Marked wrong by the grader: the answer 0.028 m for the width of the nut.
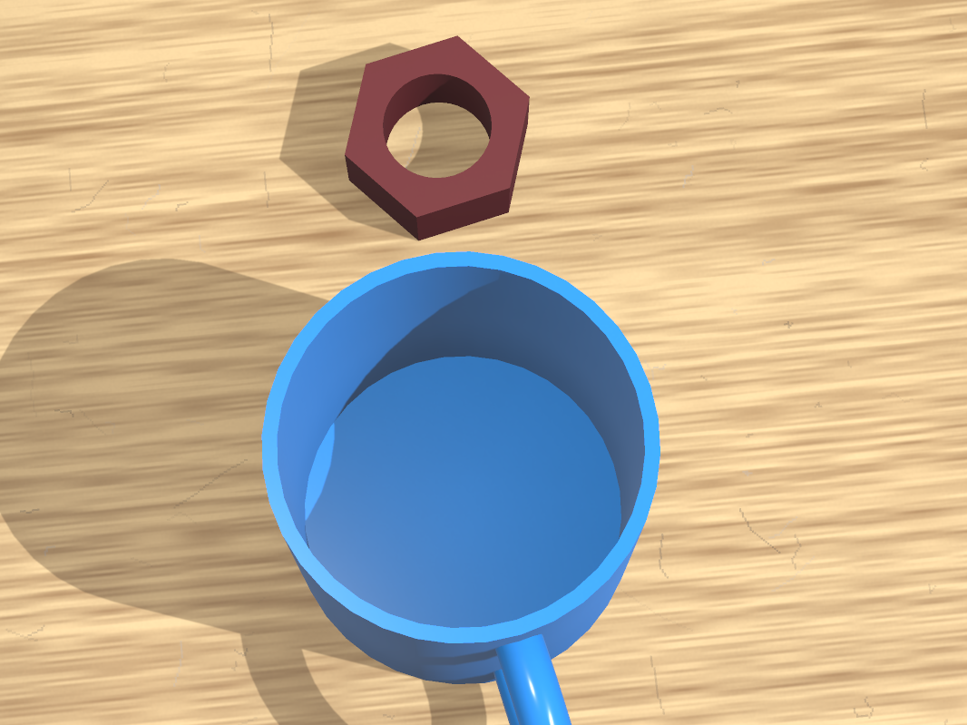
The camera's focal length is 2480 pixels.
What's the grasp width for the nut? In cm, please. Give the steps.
Depth ≈ 56.5 cm
Edges: (353, 119), (519, 156)
Apparent size = √((519 - 353)² + (156 - 119)²) = 170 px
True size = depth × apparent size / focal length = 56.5 × 170 / 2480 = 3.9 cm
